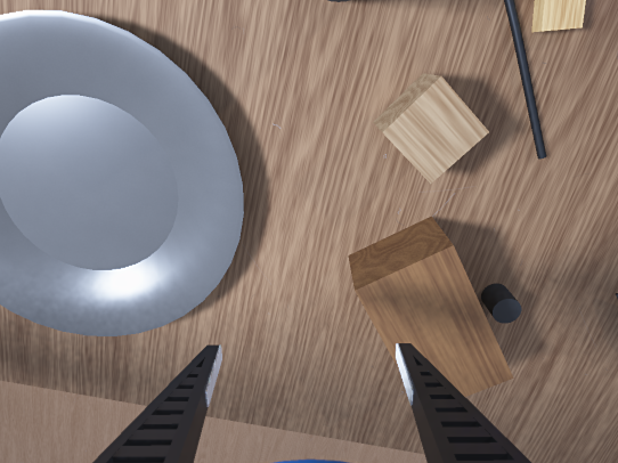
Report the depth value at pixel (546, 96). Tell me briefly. I'd say 24 centimeters.
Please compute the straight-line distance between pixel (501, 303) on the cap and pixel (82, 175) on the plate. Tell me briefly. Roughly 25.8 centimeters in a straight line.
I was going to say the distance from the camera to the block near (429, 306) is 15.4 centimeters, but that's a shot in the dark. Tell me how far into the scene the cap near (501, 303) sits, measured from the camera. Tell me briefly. Depth: 26.6 centimeters.
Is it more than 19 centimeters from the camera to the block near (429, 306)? Yes
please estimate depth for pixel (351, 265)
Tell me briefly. The camera is 26.2 centimeters from pixel (351, 265).
